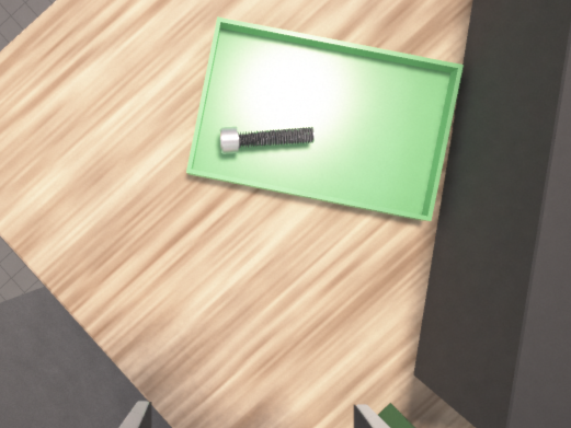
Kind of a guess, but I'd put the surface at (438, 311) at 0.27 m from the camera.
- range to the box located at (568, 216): 0.2 m
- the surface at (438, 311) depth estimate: 0.266 m
